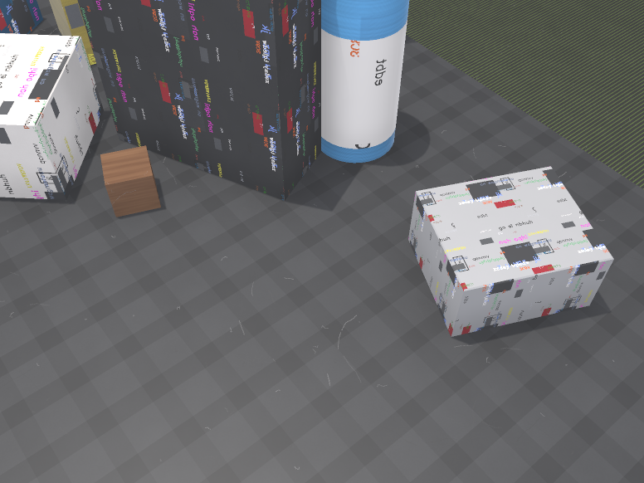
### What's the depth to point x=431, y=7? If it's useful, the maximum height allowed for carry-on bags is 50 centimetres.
about 209.3 centimetres

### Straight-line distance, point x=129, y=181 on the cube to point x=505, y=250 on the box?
about 26.2 centimetres

